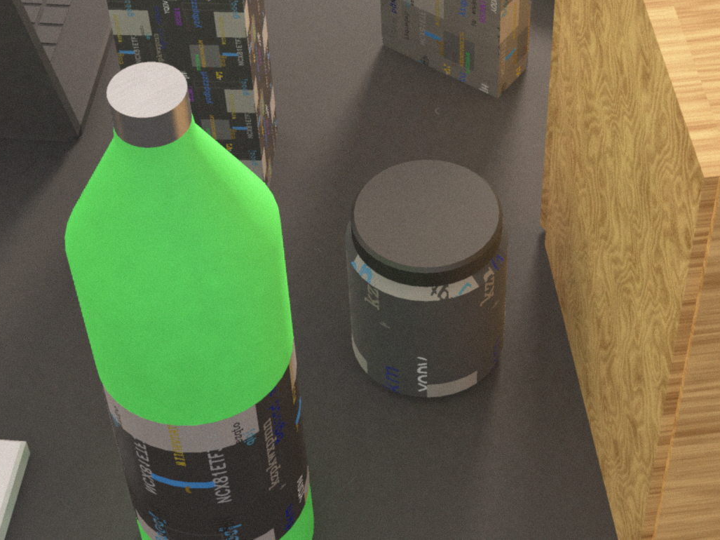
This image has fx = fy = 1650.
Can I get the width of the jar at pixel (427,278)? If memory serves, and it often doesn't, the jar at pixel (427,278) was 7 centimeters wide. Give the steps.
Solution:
Distance ≈ 86.1 cm
Opposite edges: (348, 278), (506, 278)
Size in the image = 506 - 348 = 158 px
Real size = distance · size in the image / focal length = 86.1 · 158 / 1650 = 8.2 cm
